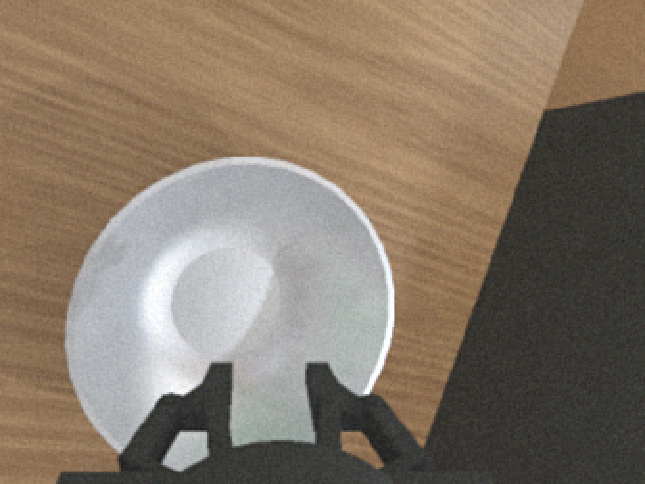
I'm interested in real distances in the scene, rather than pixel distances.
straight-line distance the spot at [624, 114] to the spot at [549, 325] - 31 centimetres
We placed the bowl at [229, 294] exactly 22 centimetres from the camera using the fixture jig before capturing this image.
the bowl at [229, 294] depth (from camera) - 22 centimetres
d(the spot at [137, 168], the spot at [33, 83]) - 6 centimetres
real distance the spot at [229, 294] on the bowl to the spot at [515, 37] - 26 centimetres
